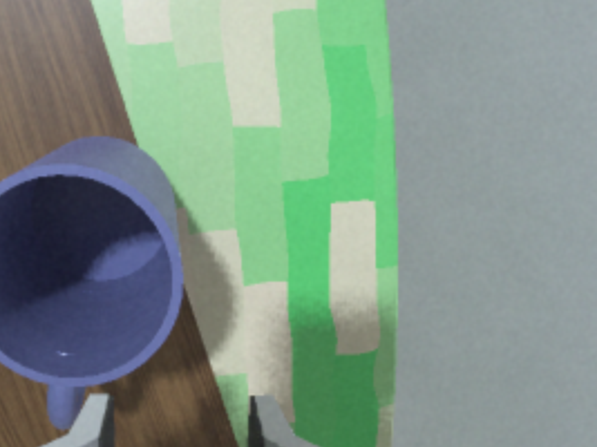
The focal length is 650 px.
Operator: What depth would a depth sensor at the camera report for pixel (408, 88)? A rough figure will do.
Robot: 36 inches.
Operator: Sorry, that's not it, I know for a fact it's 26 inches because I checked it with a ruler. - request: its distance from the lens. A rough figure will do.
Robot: 26 inches.
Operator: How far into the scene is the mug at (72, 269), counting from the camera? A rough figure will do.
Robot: 8 inches.
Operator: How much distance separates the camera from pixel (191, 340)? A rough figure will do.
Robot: 9 inches.
